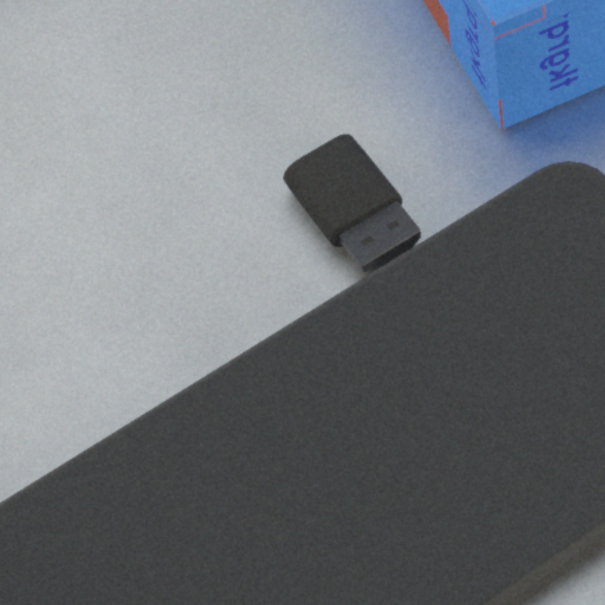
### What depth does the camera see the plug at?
48.7 cm

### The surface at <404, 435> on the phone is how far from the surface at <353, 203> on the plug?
5.3 cm

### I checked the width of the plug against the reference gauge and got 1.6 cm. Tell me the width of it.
1.6 cm

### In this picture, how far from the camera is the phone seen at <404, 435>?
44.3 cm

